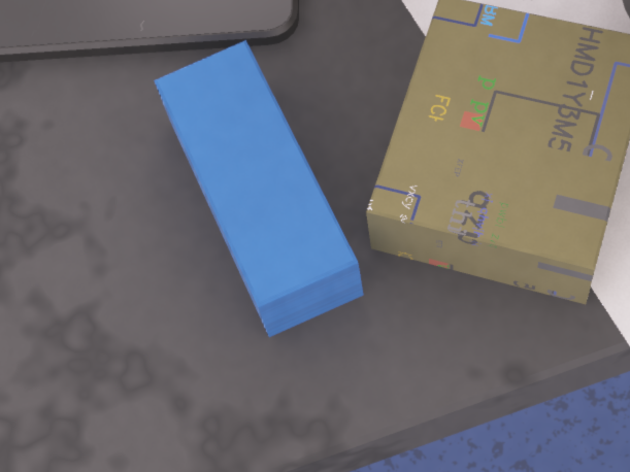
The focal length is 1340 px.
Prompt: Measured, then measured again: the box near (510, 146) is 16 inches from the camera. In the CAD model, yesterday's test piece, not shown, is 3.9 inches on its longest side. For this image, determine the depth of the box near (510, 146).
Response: 16 inches

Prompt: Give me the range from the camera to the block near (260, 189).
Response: About 16.1 inches

